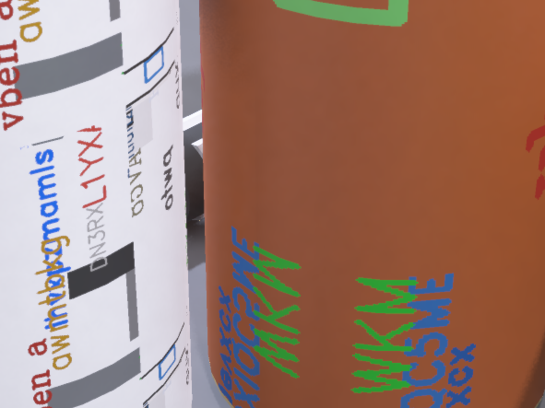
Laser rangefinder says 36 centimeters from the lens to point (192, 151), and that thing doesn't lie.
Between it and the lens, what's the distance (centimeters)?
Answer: 36 centimeters.
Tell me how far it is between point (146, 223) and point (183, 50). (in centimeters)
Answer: 22.8 centimeters.
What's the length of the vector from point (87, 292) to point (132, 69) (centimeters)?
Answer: 3.9 centimeters.
